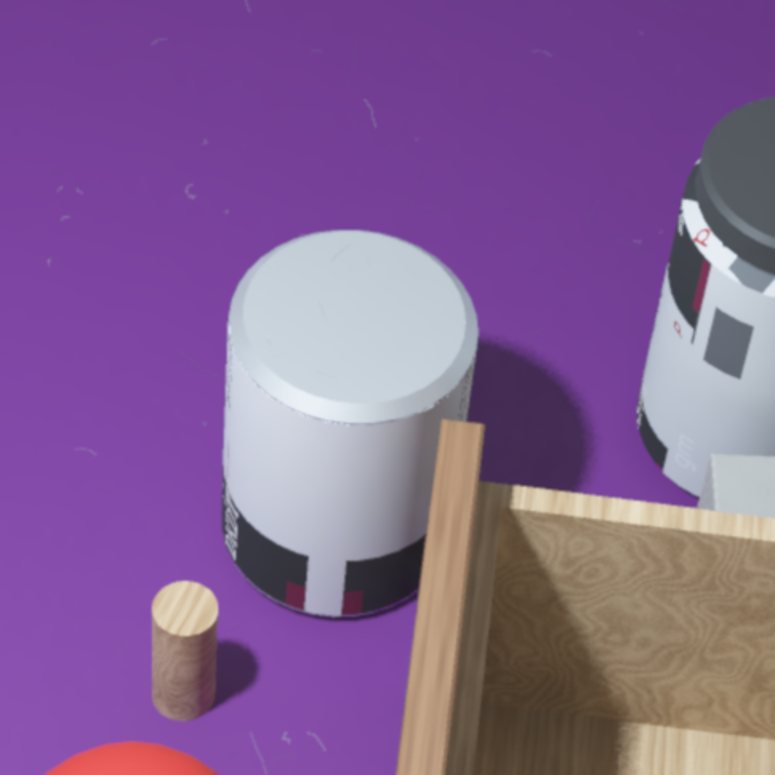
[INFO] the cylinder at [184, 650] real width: 1.9cm
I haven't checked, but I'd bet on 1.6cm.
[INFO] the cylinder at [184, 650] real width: 1.9cm
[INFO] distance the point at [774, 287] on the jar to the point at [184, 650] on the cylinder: 20.9cm
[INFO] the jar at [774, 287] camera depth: 91.1cm
